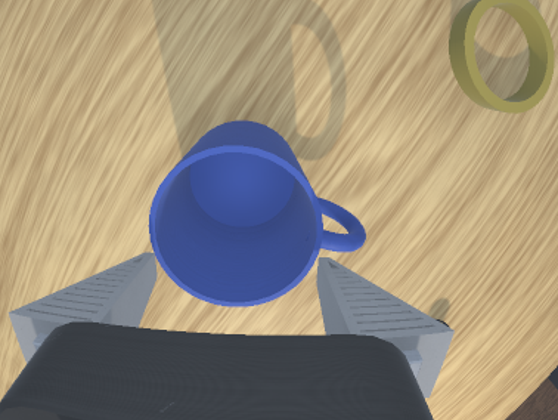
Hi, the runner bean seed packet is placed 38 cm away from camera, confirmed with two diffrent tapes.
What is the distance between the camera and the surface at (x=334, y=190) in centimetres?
28 cm
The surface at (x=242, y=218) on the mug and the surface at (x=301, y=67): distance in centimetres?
11.7 cm
